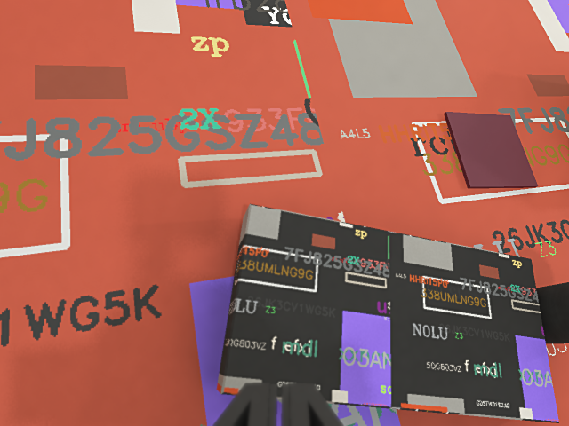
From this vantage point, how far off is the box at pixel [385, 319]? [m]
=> 0.158
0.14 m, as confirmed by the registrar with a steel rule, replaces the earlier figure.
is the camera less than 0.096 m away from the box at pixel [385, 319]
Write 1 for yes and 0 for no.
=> 0
